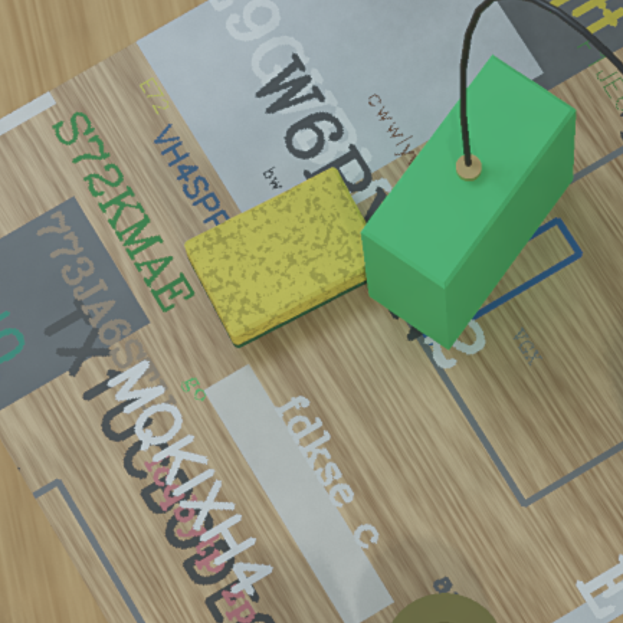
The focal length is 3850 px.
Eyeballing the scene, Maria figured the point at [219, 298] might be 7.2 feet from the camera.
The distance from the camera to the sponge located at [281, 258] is 6.5 feet.
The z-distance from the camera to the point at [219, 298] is 6.5 feet.
